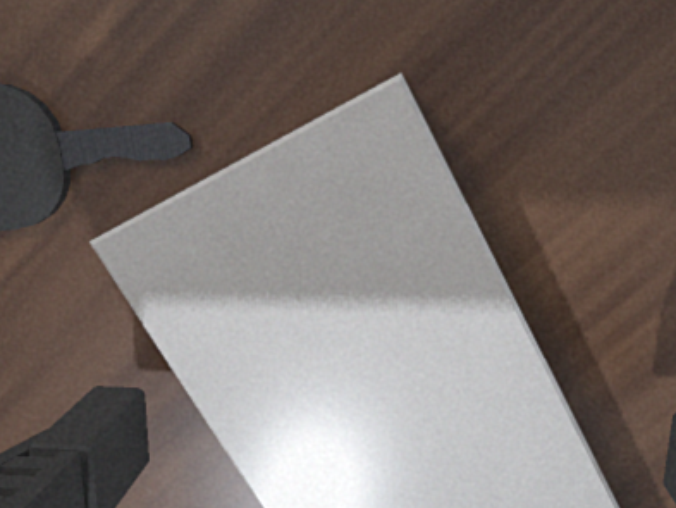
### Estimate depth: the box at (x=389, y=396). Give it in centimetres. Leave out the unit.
11.5

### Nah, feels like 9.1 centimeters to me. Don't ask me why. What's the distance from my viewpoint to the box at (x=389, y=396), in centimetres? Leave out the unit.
11.5

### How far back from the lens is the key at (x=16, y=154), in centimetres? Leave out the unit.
12.9

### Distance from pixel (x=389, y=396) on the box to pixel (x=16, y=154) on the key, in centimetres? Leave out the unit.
8.3

